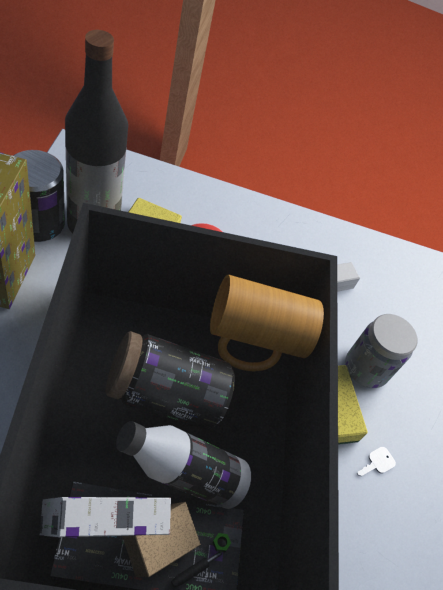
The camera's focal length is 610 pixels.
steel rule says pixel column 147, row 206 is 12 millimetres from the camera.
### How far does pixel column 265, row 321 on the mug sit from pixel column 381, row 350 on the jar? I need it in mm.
My estimate is 195 millimetres.

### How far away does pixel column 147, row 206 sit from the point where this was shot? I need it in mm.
I think there's been a mix-up: it looks like 902 millimetres, not 12 millimetres.

